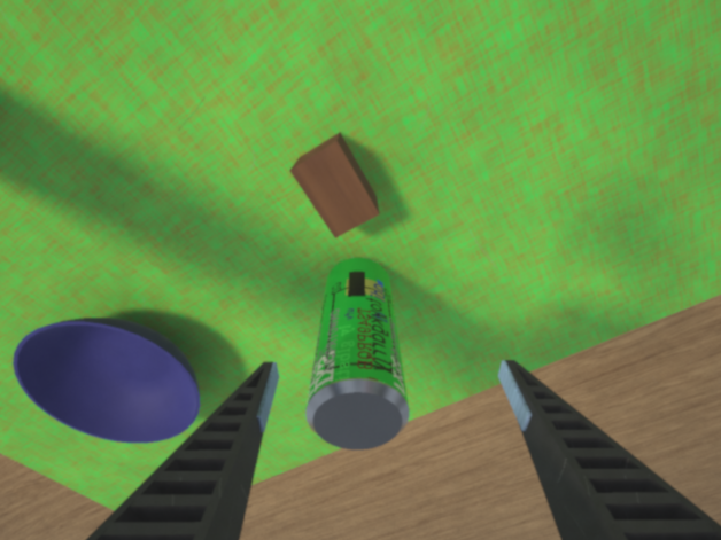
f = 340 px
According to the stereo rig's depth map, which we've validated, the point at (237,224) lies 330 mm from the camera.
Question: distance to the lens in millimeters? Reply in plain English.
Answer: 330 mm, as you mentioned.

